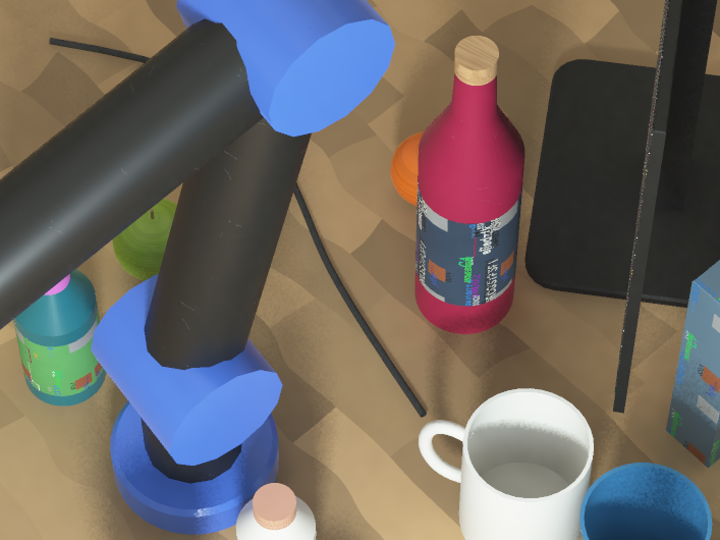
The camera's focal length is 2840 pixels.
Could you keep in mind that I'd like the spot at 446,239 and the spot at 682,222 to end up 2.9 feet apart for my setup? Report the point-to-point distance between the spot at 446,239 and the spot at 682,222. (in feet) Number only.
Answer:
0.8
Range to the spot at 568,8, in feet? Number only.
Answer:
7.7
